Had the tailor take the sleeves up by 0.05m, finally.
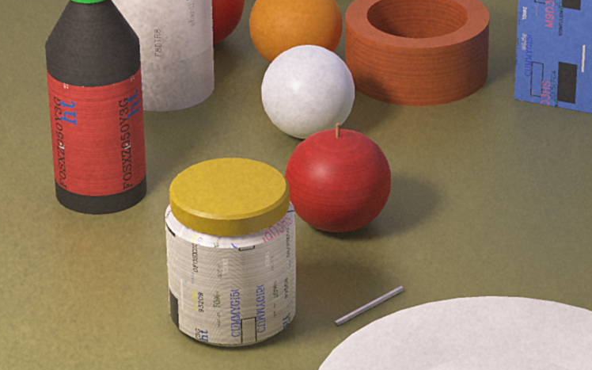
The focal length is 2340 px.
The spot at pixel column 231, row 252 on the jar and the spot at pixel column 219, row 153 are 0.3m apart.
